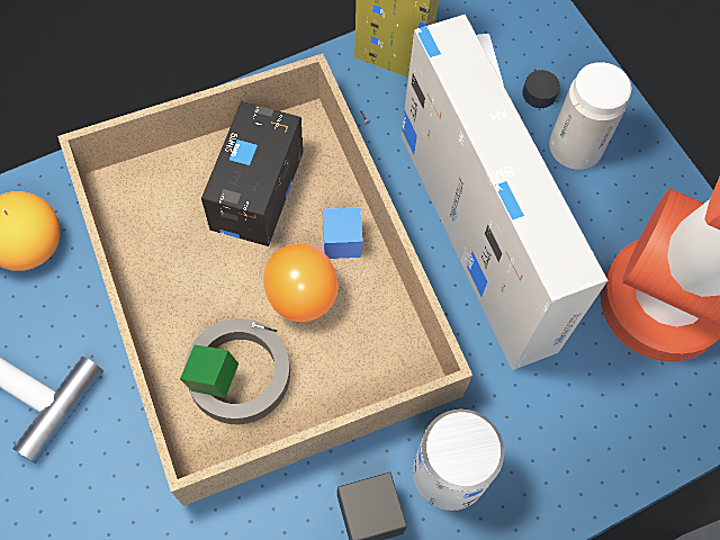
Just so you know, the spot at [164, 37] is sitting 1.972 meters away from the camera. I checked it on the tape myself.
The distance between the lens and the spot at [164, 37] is 1.972 meters.
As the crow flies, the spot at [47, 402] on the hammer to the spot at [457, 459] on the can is 0.408 meters.
